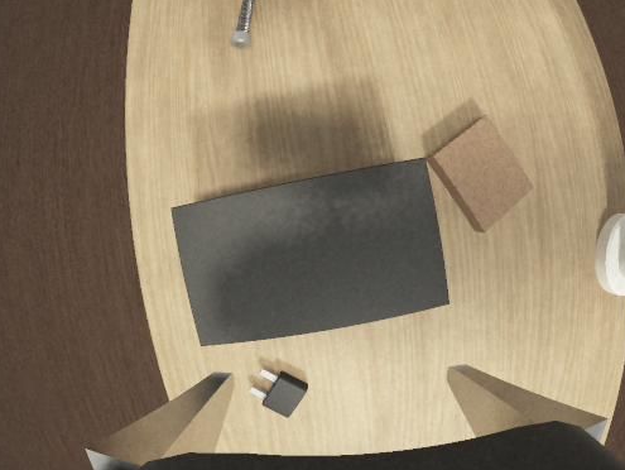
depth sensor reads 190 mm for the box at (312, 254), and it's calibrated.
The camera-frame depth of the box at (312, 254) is 190 mm.
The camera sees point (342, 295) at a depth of 191 mm.
